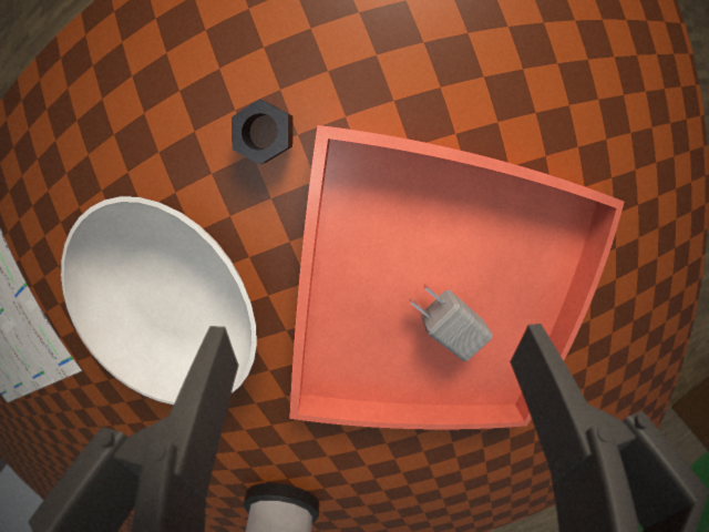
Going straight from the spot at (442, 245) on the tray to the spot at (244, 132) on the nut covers 0.14 m.
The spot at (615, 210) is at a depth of 0.18 m.
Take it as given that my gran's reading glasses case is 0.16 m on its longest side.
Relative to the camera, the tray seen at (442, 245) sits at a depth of 0.21 m.
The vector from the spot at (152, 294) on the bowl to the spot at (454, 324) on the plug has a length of 0.21 m.
